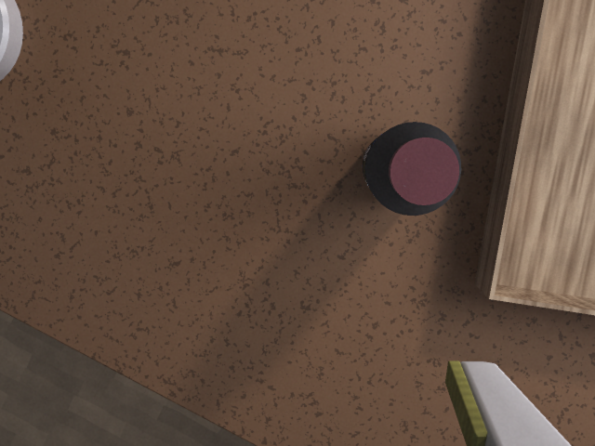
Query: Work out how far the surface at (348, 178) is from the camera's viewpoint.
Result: 40.7cm
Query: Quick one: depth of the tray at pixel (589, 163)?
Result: 38.7cm
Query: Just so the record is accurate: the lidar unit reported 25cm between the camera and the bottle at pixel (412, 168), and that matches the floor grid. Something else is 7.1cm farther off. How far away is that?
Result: 32.1cm
